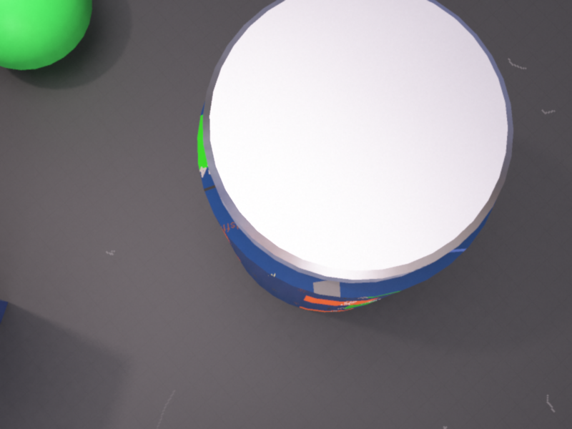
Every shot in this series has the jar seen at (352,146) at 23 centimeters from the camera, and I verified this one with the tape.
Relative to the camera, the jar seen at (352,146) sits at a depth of 23 centimeters.
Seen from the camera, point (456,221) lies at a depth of 22.6 centimeters.
